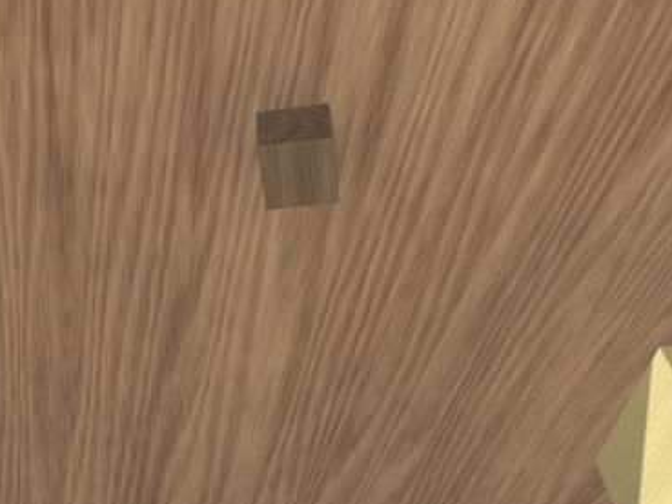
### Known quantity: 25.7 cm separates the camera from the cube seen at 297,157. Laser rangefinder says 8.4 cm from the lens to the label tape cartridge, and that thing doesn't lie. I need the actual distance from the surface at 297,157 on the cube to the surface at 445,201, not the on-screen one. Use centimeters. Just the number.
7.9

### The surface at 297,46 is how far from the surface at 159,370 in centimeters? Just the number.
18.1

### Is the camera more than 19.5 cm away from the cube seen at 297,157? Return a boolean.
True

